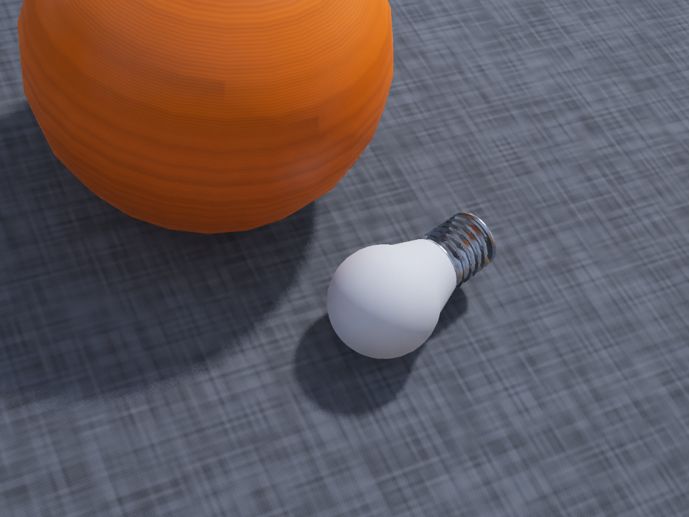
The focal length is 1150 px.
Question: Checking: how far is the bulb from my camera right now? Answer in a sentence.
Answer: That's 234 mm.

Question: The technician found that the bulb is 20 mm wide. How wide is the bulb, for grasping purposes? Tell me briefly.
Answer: 20 mm

